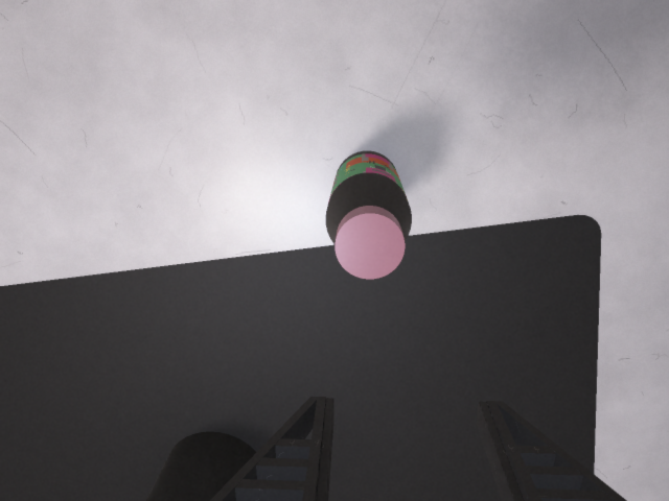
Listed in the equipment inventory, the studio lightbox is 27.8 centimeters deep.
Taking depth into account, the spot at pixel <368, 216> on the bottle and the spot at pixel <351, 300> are 17 centimeters apart.
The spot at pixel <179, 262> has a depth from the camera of 36.6 centimeters.
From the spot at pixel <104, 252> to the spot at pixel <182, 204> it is 7.4 centimeters.
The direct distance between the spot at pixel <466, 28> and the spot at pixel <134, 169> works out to 24 centimeters.
